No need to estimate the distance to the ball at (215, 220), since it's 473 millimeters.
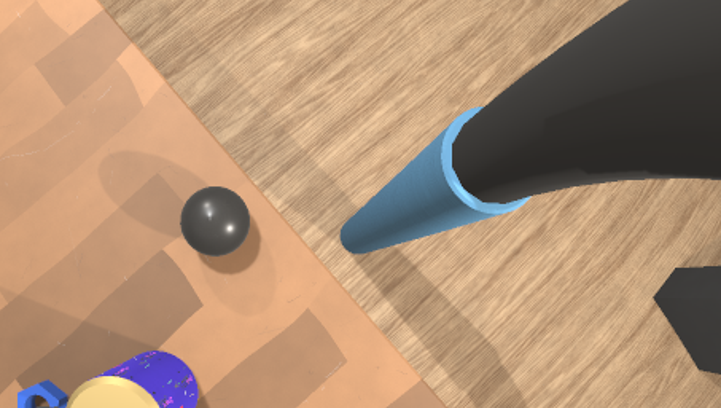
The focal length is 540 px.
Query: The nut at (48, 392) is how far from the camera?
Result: approximately 467 millimeters
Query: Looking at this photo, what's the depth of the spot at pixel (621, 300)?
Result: approximately 1773 millimeters
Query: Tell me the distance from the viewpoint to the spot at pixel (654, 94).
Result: approximately 189 millimeters
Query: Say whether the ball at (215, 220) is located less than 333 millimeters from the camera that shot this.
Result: no
